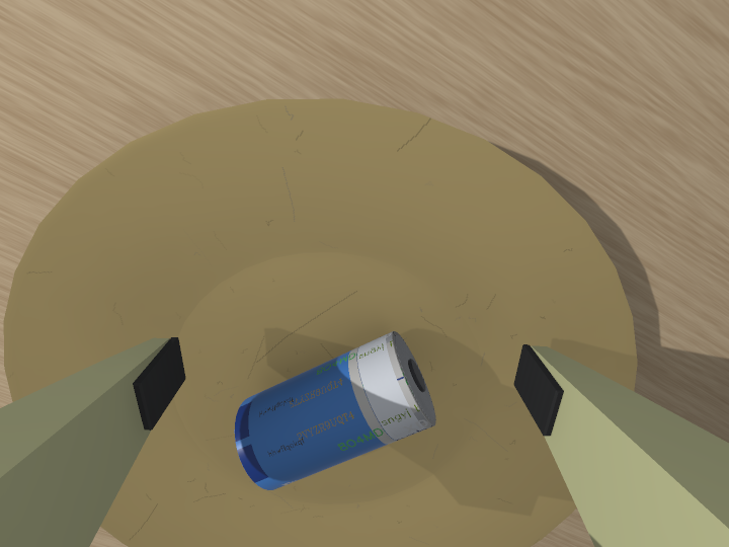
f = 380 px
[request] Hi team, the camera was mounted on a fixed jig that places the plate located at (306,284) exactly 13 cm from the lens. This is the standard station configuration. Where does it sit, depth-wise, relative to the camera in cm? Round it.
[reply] 13 cm
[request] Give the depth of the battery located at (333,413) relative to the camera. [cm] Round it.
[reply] 11 cm
